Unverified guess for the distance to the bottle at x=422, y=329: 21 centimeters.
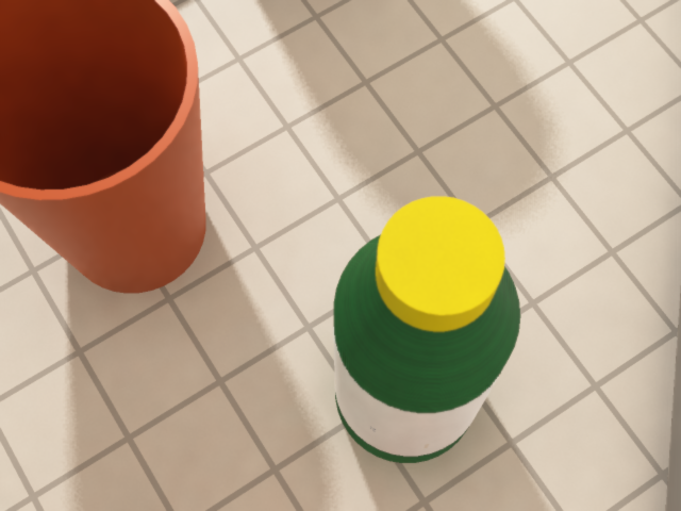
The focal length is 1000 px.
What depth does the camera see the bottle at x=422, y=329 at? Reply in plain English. The bottle at x=422, y=329 sits 24.1 centimeters from the camera.
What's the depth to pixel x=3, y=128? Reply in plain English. The distance from the camera to pixel x=3, y=128 is 32.5 centimeters.
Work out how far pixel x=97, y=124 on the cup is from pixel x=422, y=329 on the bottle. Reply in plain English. The distance from pixel x=97, y=124 on the cup to pixel x=422, y=329 on the bottle is 17.5 centimeters.
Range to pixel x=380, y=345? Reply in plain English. Pixel x=380, y=345 has a depth from the camera of 25.6 centimeters.
